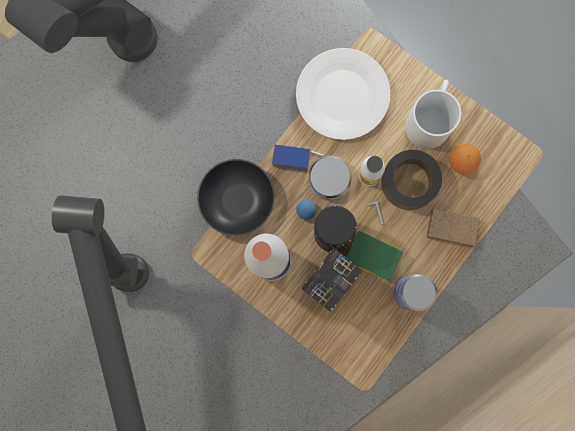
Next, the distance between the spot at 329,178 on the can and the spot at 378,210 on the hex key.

approx. 0.12 metres

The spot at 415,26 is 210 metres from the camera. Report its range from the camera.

210 metres can't be right. It looks like about 2.31 metres.

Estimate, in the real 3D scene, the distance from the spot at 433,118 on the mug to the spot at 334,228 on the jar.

approx. 0.35 metres

